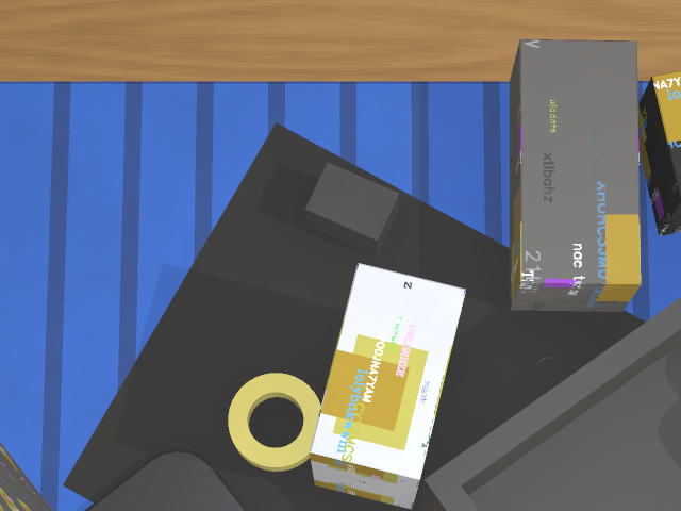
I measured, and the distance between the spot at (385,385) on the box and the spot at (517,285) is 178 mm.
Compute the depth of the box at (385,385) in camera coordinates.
~1317 mm
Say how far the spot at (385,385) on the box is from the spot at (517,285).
178 mm
